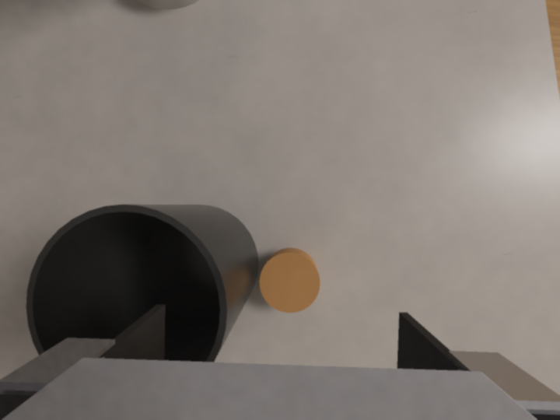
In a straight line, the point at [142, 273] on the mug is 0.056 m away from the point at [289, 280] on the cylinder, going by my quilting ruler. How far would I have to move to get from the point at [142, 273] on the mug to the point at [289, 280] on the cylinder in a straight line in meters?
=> 0.056 meters
